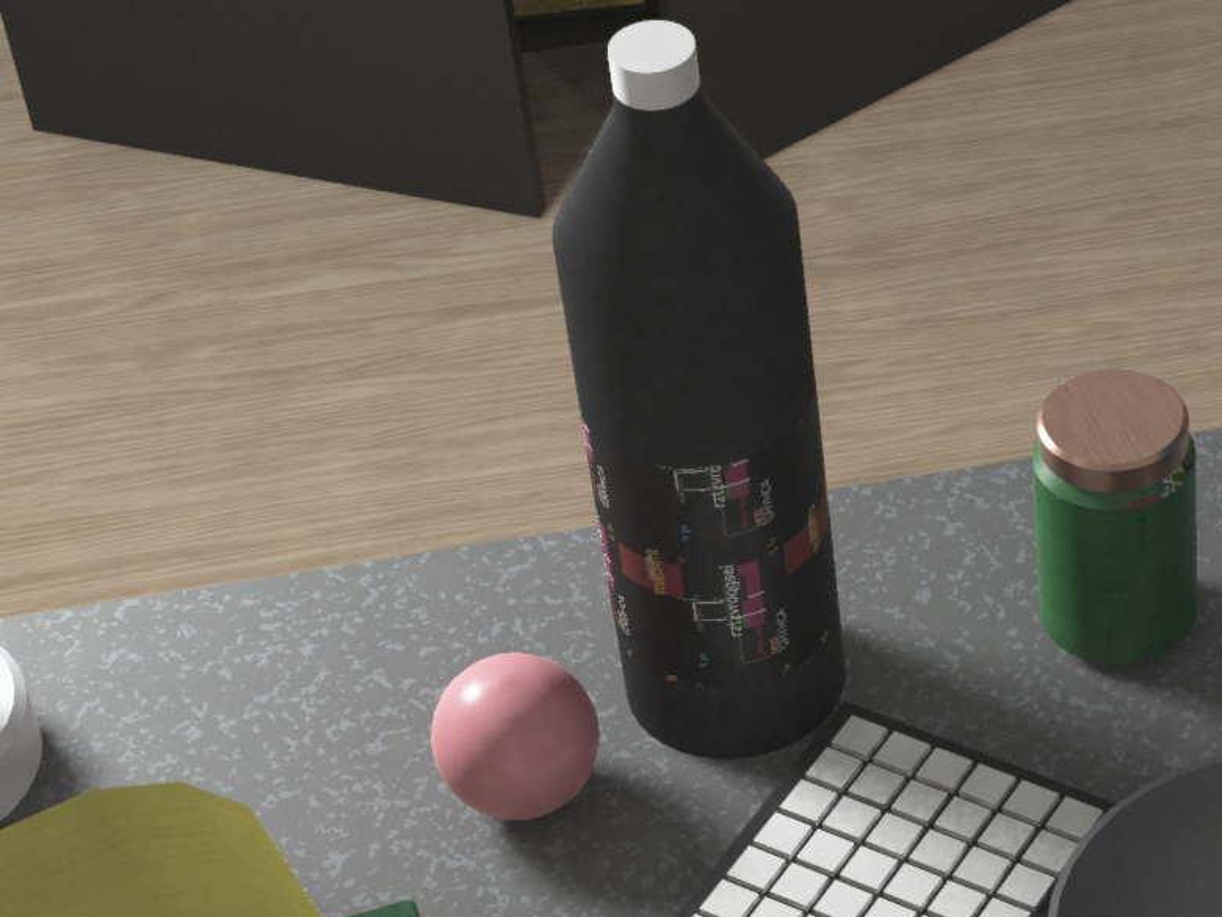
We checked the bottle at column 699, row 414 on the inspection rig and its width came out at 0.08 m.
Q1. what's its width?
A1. The bottle at column 699, row 414 has a width of 0.08 m.

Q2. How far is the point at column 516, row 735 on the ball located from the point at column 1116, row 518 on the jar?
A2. The point at column 516, row 735 on the ball and the point at column 1116, row 518 on the jar are 0.23 m apart.

